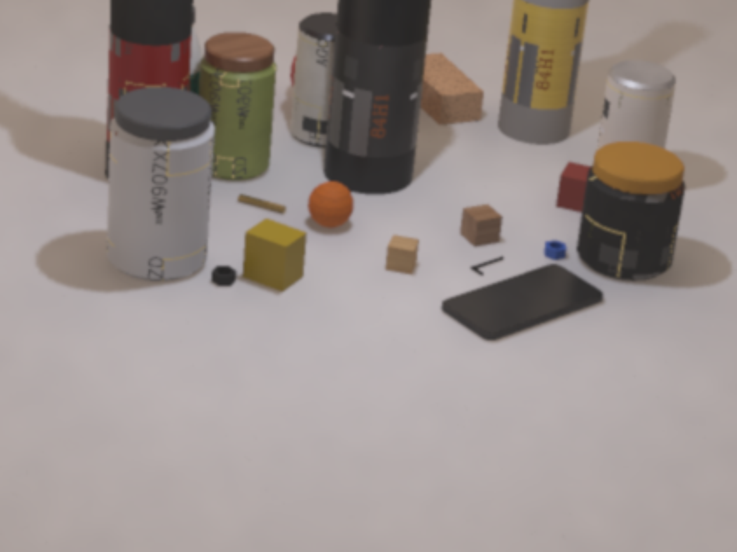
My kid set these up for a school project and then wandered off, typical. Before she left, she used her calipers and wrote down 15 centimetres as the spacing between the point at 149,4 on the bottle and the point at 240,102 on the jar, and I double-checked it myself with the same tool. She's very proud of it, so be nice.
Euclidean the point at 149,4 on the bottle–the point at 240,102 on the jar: 15 centimetres
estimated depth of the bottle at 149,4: 205 centimetres
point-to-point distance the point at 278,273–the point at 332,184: 15 centimetres
